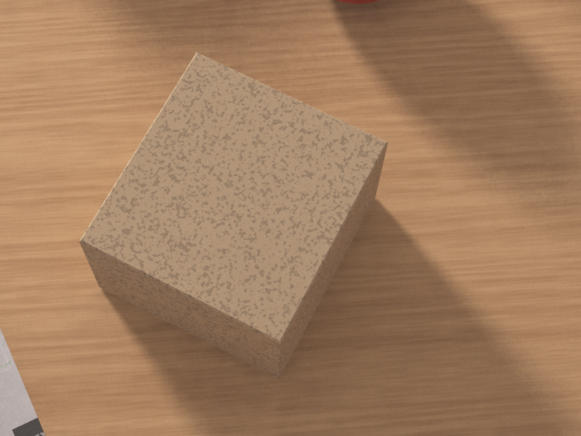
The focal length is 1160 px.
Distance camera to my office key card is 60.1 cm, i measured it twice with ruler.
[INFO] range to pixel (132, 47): 62.3 cm
